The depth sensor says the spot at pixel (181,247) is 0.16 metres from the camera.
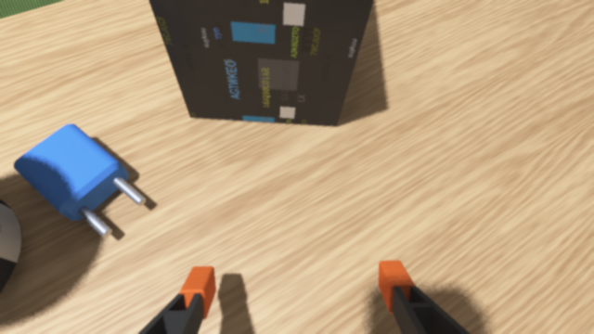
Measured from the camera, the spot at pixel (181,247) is 0.16 metres away.
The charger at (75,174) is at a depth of 0.15 metres.
